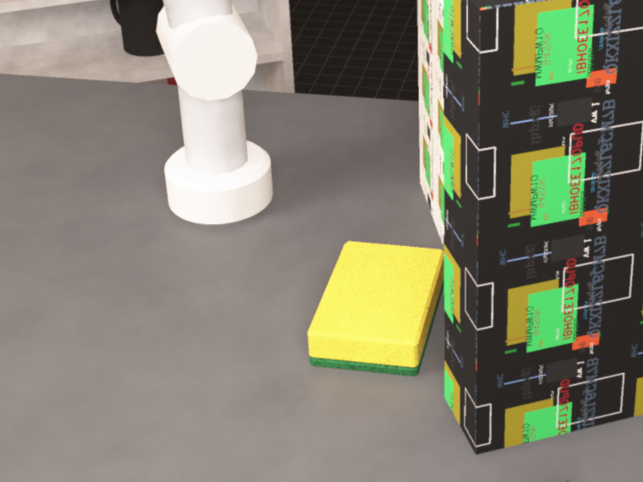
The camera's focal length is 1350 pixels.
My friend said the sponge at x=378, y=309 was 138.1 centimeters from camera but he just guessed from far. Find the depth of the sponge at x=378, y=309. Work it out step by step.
Real span ≈ 7.2 cm
Opposite edges: (320, 302), (435, 313)
Apparent span = √((435 - 320)² + (313 - 302)²) = 116 px
Distance = focal length · real span / apparent span = 1350 · 7.2 / 116 = 83.8 cm
